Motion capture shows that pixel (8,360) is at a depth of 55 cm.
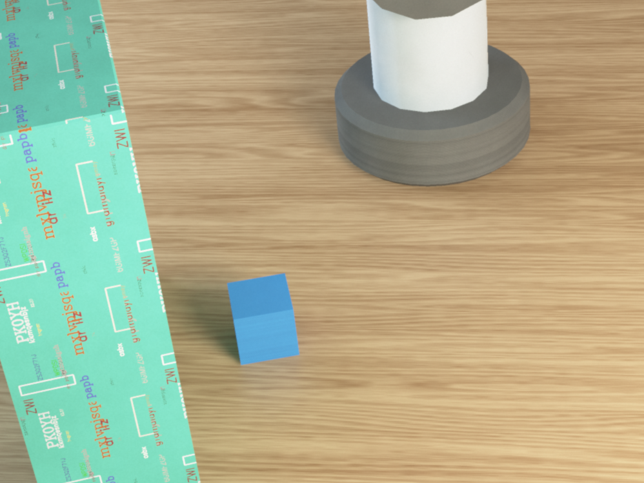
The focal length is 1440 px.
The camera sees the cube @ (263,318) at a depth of 68.9 cm.
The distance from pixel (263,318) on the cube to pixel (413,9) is 18.5 cm.
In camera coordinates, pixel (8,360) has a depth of 55 cm.
